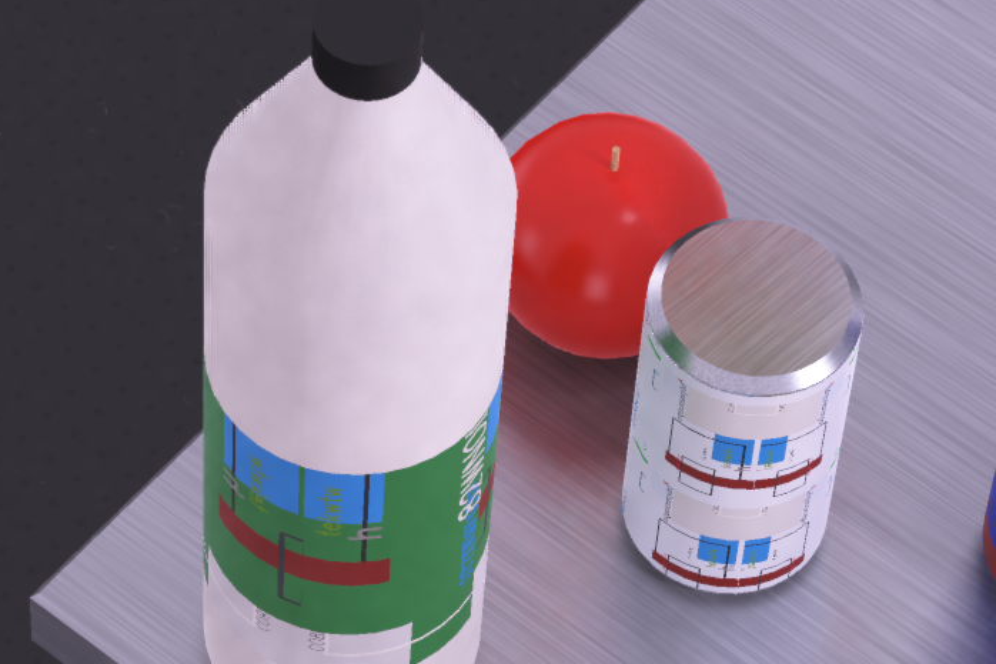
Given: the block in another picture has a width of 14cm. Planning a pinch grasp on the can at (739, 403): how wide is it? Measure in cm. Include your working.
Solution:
Distance ≈ 158.0 cm
Edges: (635, 388), (843, 422)
Apparent size = √((843 − 635)² + (422 − 388)²) = 211 px
Focal length ≈ 5140 px
Real size = distance × apparent size / focal length = 158.0 × 211 / 5140 = 6.5 cm
